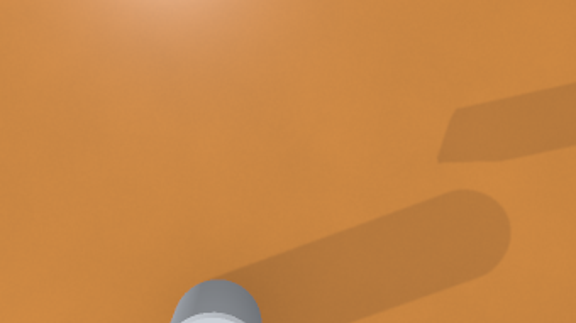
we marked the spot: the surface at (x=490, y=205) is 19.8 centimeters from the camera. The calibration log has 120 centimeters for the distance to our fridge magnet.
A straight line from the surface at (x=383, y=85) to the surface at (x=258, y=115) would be 3.2 centimeters long.
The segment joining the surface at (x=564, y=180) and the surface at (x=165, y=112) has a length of 10.1 centimeters.
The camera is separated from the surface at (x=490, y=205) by 19.8 centimeters.
